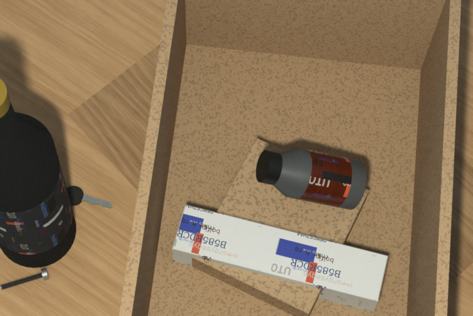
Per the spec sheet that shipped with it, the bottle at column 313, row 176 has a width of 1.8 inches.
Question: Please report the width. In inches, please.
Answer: 1.8 inches.

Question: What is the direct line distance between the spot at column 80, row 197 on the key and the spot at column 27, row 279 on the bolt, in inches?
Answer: 3.7 inches.

